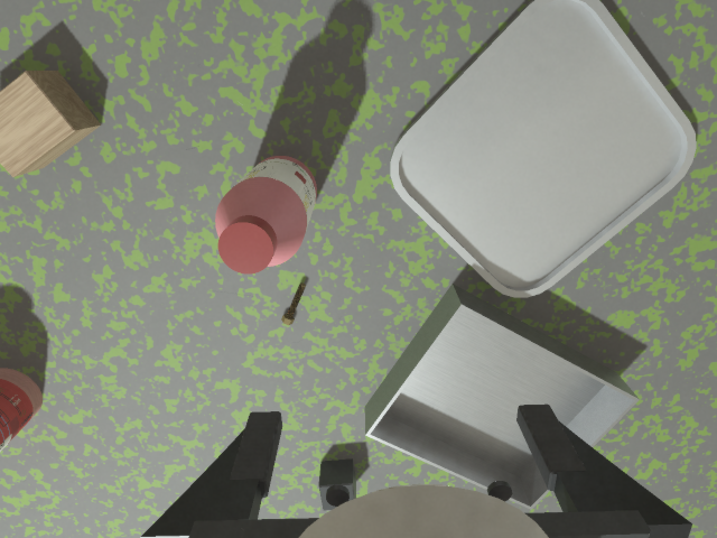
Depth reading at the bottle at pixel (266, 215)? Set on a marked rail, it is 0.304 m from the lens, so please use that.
0.304 m
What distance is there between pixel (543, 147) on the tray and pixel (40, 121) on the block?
0.412 m
